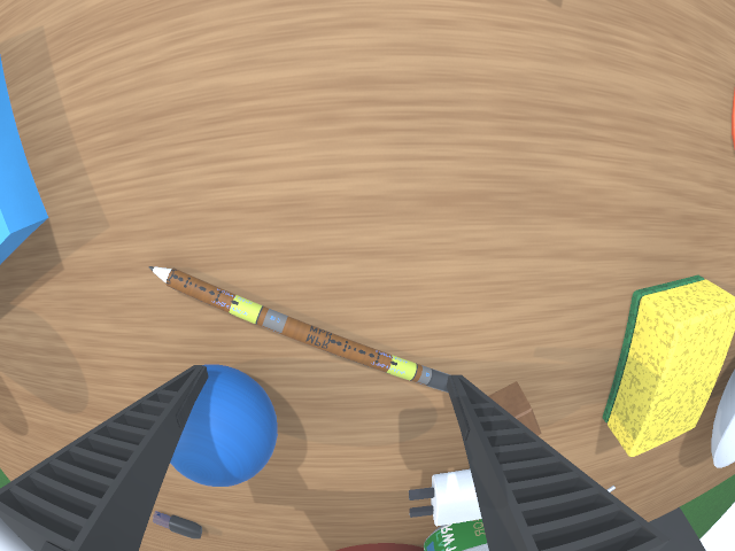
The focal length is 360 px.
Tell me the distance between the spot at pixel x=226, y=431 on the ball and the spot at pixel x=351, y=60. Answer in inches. 5.6 inches
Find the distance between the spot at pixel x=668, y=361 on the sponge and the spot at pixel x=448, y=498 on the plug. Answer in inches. 5.4 inches
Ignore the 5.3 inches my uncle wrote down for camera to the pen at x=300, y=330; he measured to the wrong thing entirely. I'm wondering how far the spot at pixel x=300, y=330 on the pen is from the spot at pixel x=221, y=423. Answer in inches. 1.9 inches
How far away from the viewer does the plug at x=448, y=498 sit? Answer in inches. 6.8 inches
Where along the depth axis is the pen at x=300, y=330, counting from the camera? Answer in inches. 5.7 inches
